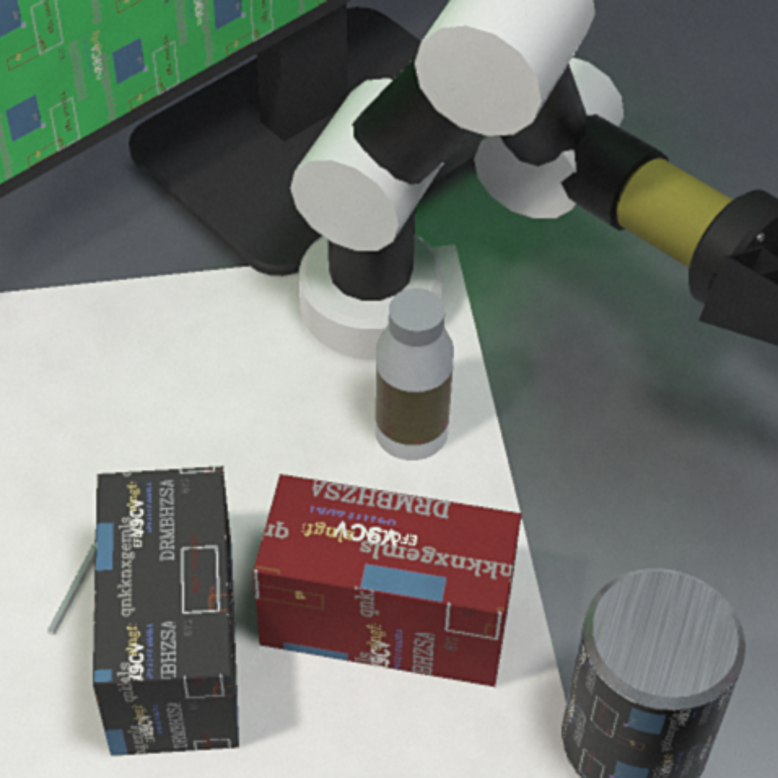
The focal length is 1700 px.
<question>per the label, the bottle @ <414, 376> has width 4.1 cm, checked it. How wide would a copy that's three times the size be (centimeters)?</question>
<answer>12.3</answer>
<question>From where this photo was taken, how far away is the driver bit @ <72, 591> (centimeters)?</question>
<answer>92.9</answer>
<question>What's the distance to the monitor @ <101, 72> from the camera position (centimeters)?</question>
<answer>96.2</answer>
